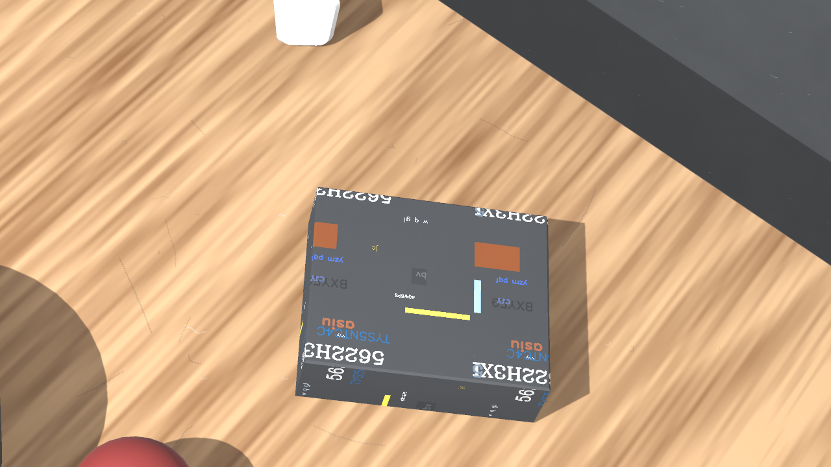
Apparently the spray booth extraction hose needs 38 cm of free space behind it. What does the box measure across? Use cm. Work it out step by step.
Distance from the camera ≈ 61.9 cm
Endpoints: (303, 290), (548, 318)
Apparent size = √((548 - 303)² + (318 - 290)²) = 247 px
Focal length ≈ 1710 px
True size = distance from the camera × apparent size / focal length = 61.9 × 247 / 1710 = 8.9 cm
